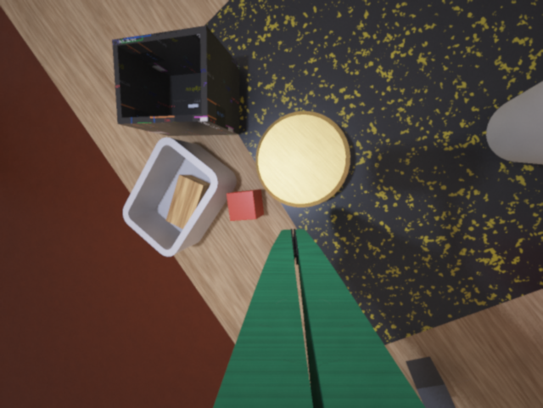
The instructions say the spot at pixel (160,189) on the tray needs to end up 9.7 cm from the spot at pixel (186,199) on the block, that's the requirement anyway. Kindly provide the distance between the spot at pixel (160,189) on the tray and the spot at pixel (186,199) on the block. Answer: approximately 4.5 cm
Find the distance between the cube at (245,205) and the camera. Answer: approximately 22.6 cm
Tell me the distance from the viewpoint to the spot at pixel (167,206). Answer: approximately 28 cm
